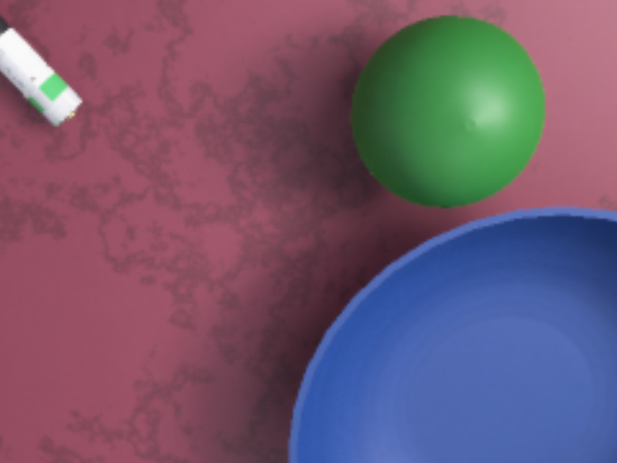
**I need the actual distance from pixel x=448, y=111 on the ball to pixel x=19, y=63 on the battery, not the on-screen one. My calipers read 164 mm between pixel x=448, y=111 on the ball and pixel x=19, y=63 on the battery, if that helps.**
164 mm

